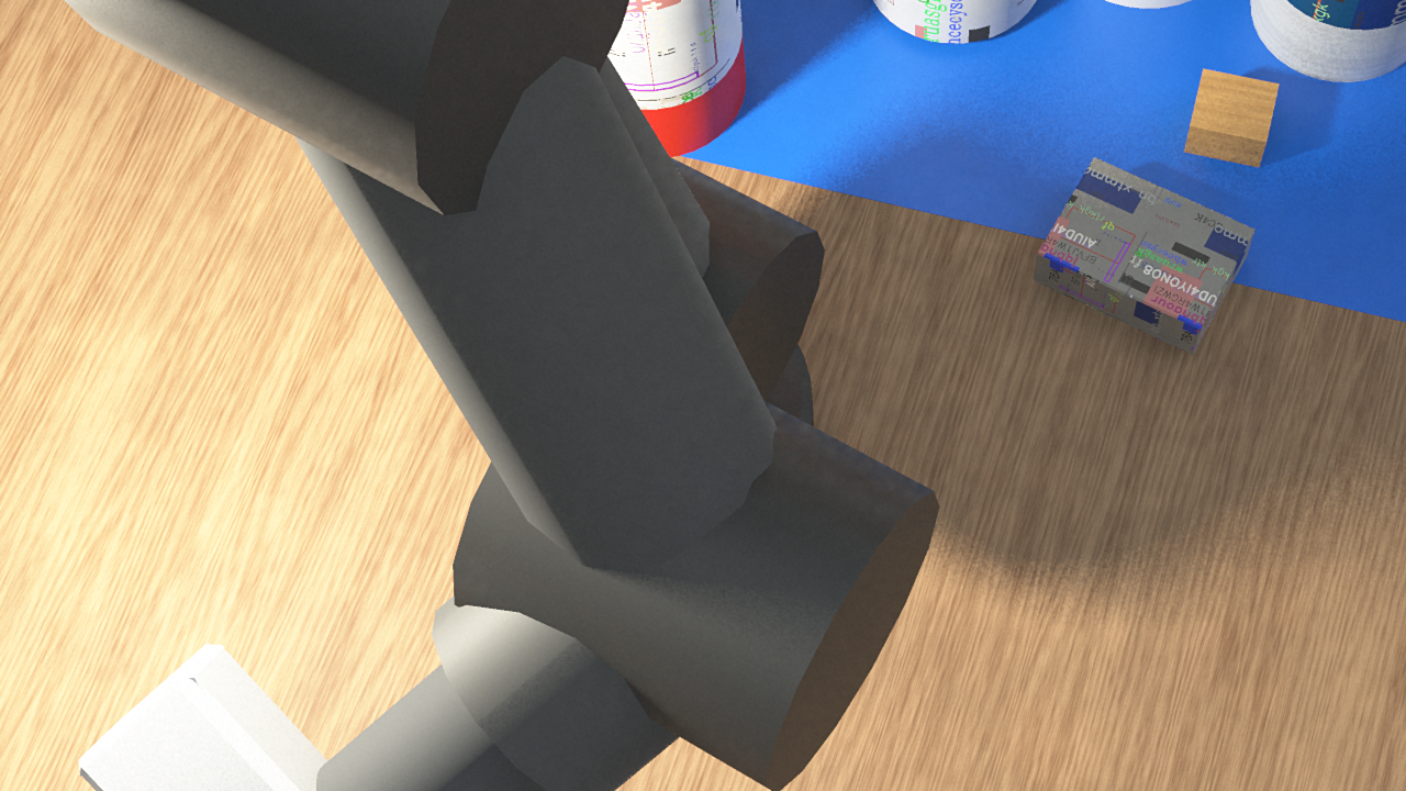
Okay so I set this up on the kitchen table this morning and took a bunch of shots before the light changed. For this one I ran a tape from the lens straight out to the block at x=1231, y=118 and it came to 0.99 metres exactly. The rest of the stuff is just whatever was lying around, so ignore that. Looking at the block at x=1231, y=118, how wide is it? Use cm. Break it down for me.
Depth = 99.0 cm, as given
Edge pixels: (1194, 109), (1269, 126)
Size in pixels = sqrt((1269 - 1194)**2 + (126 - 109)**2) = 77 px
Focal length ~ 2360 px
True size = depth * size in pixels / focal length = 99.0 * 77 / 2360 = 3.2 cm
